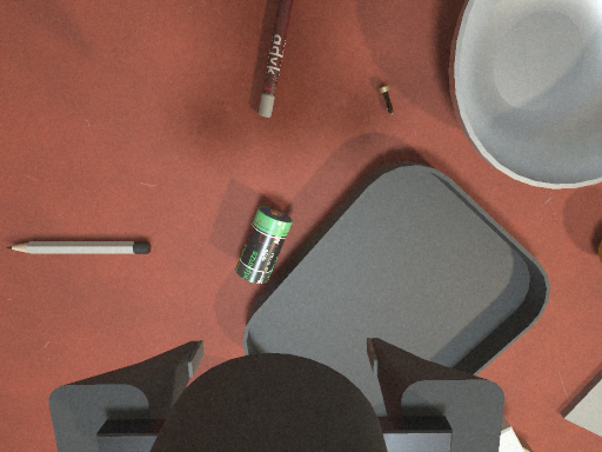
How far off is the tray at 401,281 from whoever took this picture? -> 28.3 centimetres
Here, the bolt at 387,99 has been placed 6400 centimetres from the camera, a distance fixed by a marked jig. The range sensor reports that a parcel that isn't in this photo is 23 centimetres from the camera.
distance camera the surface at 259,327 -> 29 centimetres
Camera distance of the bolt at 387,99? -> It looks closer to 23.8 centimetres, so I'd double-check that 6400 centimetres.
